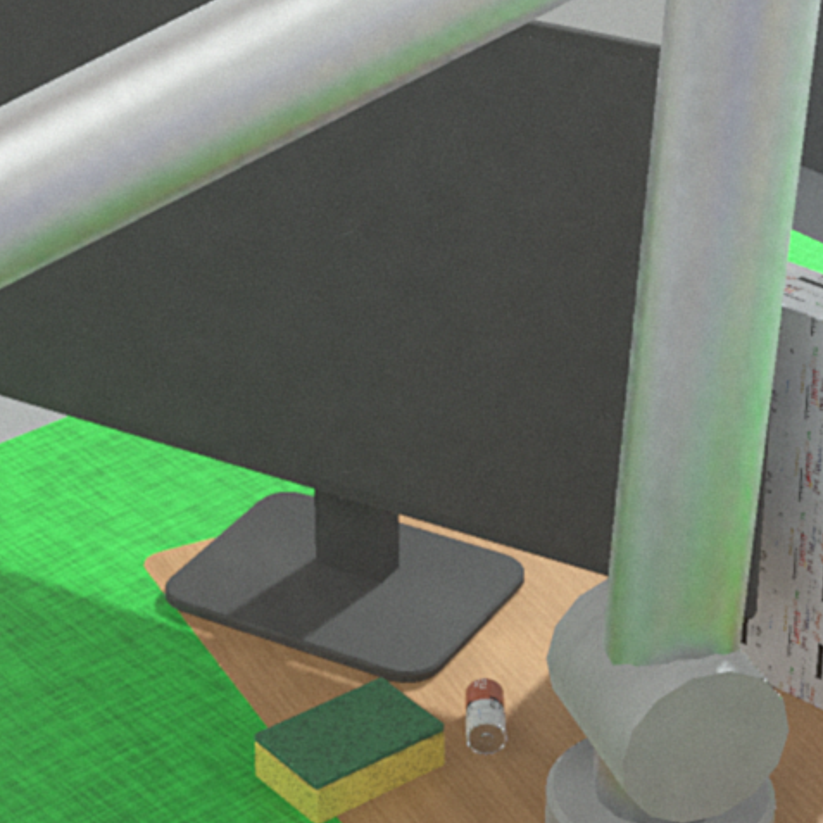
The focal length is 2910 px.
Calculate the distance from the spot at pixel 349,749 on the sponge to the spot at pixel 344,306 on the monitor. Around 0.3 meters
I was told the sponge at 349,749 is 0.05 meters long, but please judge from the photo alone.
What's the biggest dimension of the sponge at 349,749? Around 0.11 meters
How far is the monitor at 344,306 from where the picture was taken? Around 1.96 meters
